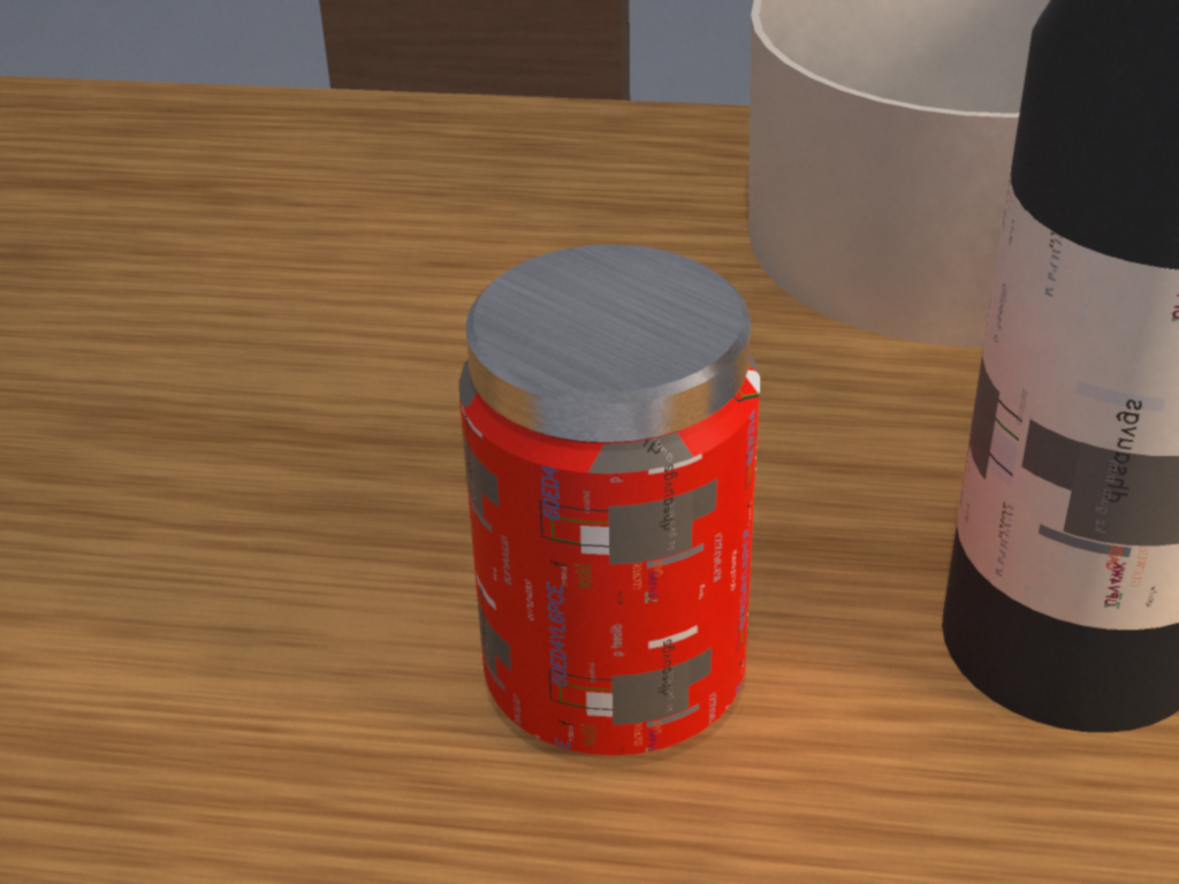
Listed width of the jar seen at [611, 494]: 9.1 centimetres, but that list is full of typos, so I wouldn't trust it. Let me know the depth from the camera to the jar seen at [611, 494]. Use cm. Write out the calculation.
True span ≈ 7.3 cm
Edge pixels: (469, 500), (753, 500)
Span in the image = 753 - 469 = 284 px
Focal length ≈ 1600 px
Distance = focal length · true span / span in the image = 1600 · 7.3 / 284 = 41.1 cm
